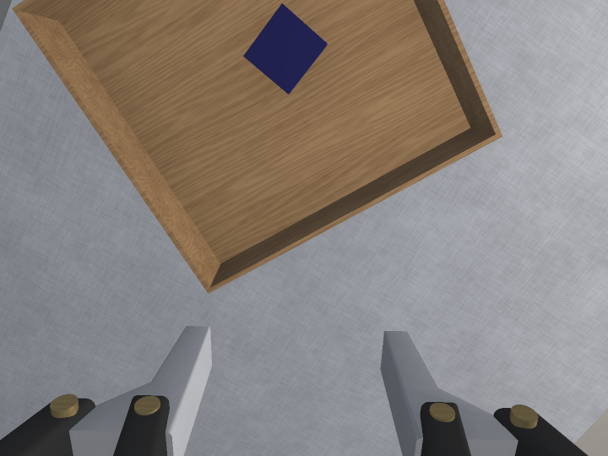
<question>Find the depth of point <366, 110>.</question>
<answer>About 0.42 m</answer>
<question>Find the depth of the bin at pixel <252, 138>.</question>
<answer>About 0.42 m</answer>
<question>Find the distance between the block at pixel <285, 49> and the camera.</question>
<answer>About 0.35 m</answer>
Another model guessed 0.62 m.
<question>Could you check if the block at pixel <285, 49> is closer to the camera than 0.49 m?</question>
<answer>Yes</answer>
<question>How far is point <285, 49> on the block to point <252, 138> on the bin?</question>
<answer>About 0.09 m</answer>
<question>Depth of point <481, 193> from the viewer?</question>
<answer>About 0.44 m</answer>
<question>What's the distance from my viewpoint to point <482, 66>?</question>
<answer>About 0.41 m</answer>
